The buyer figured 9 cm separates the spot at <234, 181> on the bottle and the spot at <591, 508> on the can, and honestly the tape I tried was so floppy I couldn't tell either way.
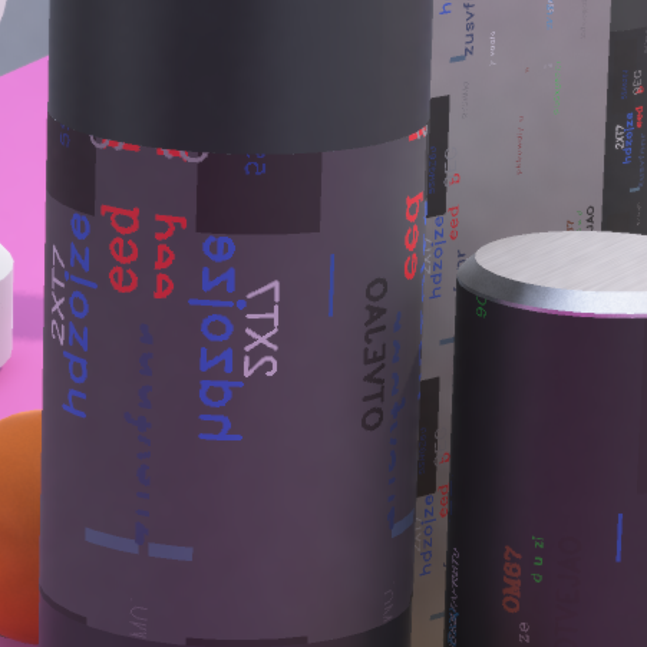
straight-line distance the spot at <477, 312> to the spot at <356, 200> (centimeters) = 5
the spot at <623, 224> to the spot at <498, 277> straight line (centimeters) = 28
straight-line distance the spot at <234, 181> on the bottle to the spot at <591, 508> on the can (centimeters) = 11
